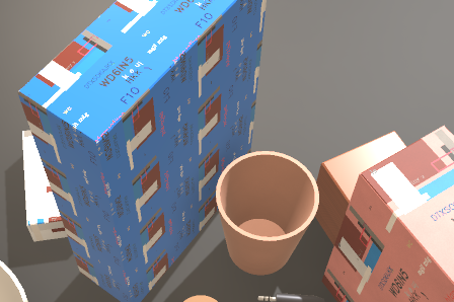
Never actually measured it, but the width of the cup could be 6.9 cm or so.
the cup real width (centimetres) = 7.1
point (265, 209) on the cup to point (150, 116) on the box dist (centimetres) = 21.5
